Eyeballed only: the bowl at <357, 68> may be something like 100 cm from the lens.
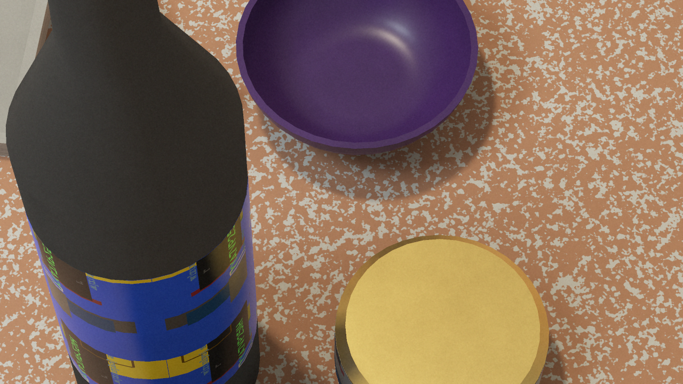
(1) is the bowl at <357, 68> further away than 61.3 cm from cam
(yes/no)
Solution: Yes
